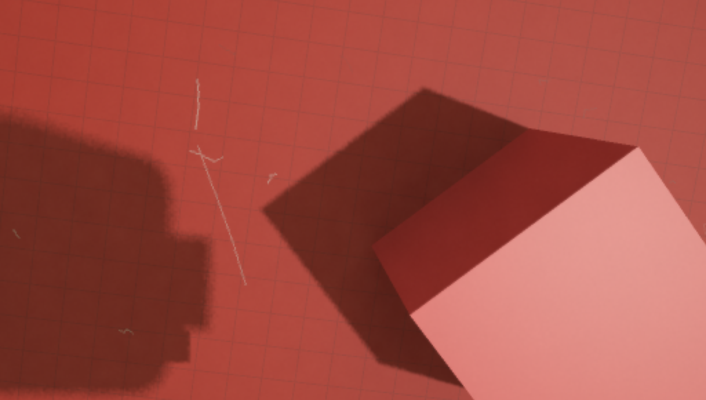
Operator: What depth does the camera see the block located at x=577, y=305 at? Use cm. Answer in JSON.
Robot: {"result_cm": 11.8}
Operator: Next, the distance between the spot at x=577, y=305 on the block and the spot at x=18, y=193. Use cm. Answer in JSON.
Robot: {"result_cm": 12.7}
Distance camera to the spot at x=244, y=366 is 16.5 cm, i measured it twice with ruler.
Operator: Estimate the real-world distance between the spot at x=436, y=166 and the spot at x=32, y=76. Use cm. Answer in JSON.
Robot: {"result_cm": 10.1}
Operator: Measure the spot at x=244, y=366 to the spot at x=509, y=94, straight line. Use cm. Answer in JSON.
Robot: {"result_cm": 9.6}
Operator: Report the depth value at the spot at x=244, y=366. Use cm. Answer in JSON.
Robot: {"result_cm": 16.5}
